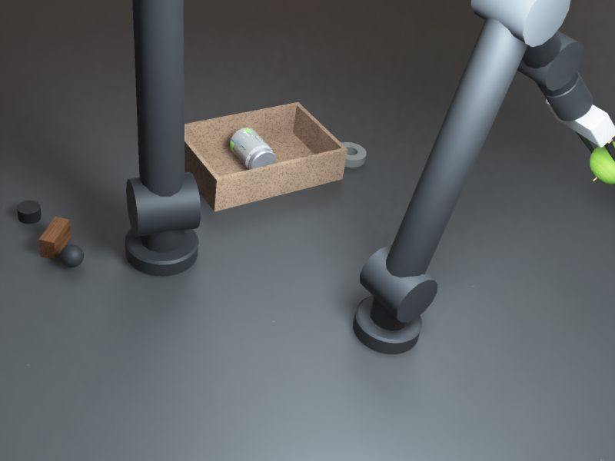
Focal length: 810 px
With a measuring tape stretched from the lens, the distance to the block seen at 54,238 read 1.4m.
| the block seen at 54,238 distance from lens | 1.4m |
